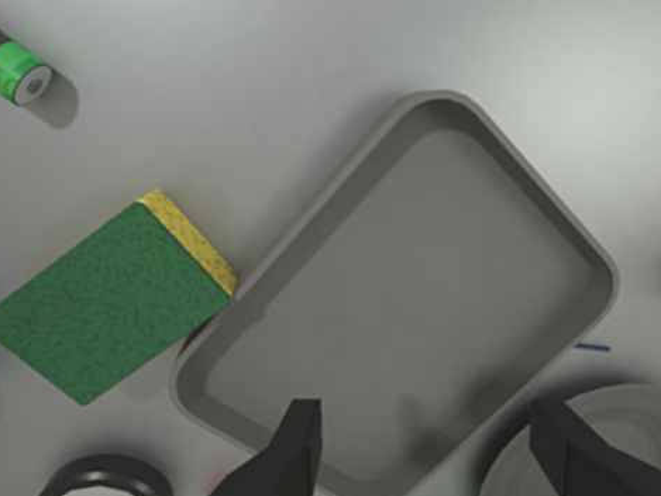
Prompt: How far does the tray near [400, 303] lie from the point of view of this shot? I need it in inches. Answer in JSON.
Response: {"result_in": 11.6}

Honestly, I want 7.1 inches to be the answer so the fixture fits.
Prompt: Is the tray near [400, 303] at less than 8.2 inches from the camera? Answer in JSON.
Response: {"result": false}

